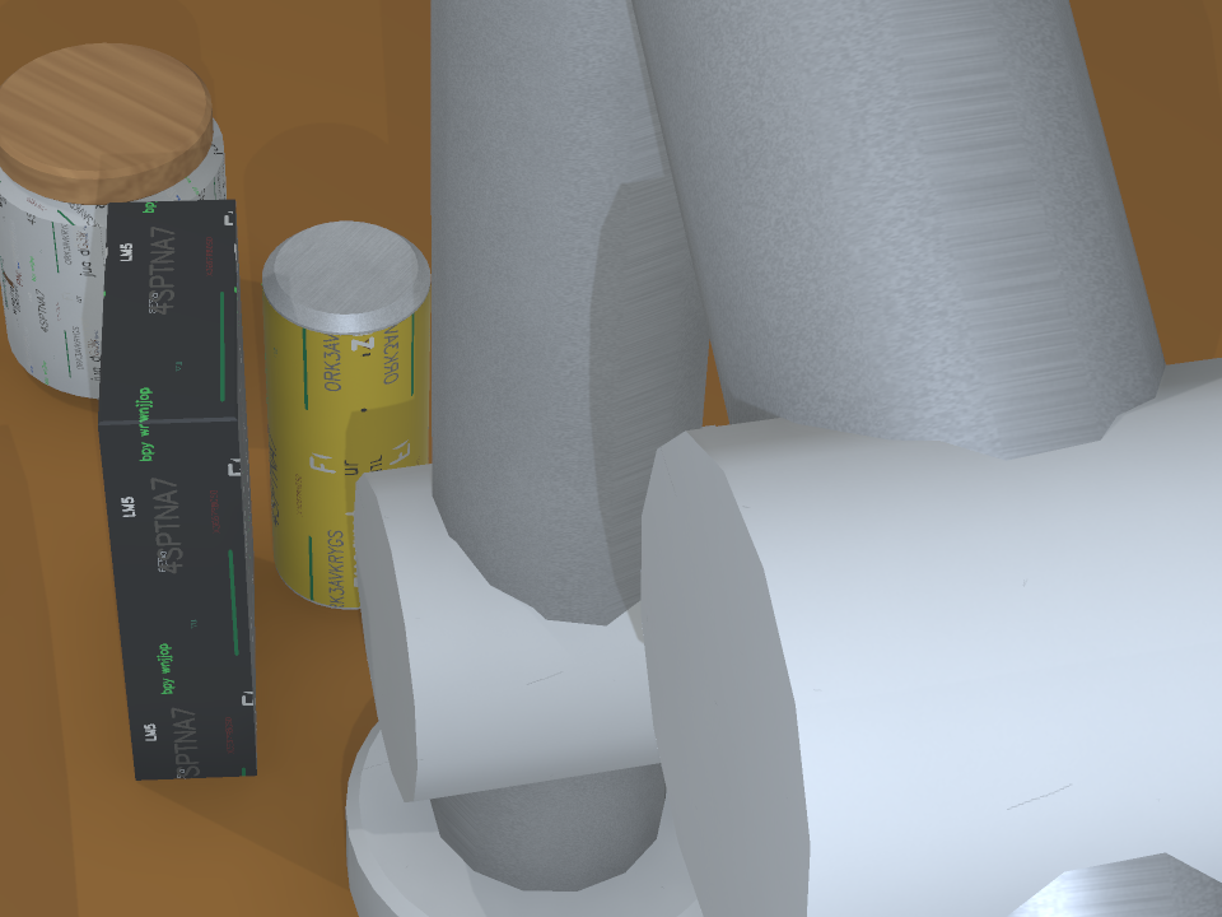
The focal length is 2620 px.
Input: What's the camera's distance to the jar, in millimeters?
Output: 894 millimetres
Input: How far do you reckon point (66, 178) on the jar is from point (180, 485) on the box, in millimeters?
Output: 186 millimetres
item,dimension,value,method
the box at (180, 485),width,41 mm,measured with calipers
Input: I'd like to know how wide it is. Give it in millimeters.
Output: 41 millimetres
